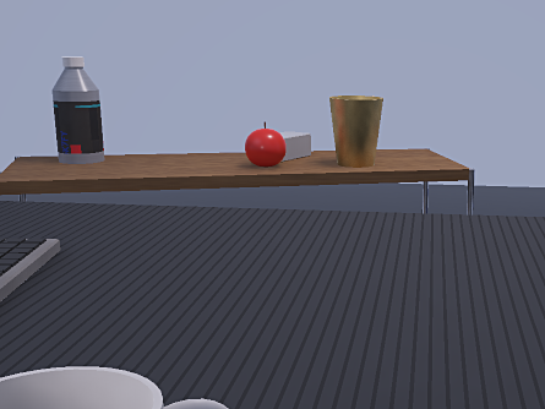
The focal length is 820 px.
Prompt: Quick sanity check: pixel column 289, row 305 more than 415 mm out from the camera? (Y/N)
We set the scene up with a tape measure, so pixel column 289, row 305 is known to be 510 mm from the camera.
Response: Y.

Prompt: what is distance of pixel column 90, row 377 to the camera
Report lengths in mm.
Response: About 253 mm.

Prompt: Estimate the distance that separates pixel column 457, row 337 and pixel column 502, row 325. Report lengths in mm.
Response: About 36 mm.

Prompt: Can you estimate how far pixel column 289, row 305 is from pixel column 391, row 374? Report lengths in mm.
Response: About 121 mm.

